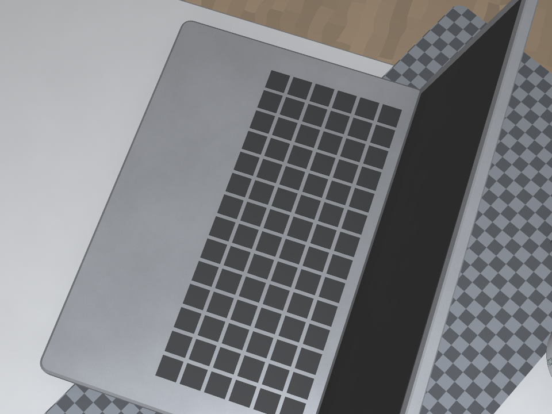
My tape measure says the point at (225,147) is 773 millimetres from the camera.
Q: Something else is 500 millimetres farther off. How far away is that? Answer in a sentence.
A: That comes to 1273 millimetres.
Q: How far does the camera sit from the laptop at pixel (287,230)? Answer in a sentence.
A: The laptop at pixel (287,230) is at a depth of 750 millimetres.
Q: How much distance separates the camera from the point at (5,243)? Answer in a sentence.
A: The distance between the lens and the point at (5,243) is 761 millimetres.
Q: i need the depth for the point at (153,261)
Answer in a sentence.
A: The point at (153,261) is at a depth of 742 millimetres.
